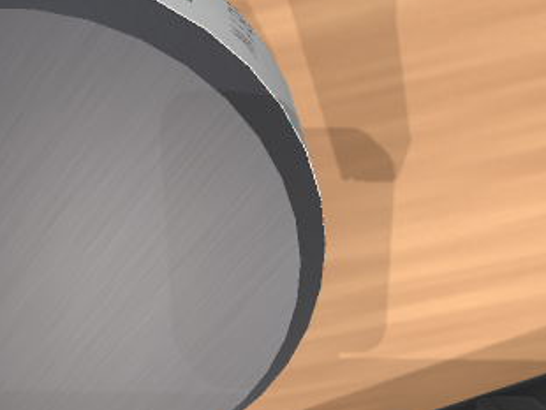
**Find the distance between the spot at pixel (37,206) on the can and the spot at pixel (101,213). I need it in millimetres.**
9mm

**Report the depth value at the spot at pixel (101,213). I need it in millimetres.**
104mm

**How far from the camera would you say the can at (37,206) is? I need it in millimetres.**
102mm

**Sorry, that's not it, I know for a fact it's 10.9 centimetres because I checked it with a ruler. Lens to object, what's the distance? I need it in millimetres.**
109mm

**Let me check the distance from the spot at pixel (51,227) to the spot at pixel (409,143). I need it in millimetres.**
72mm

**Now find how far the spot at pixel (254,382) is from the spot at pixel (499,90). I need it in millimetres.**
69mm

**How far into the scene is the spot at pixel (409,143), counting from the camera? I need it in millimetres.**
150mm

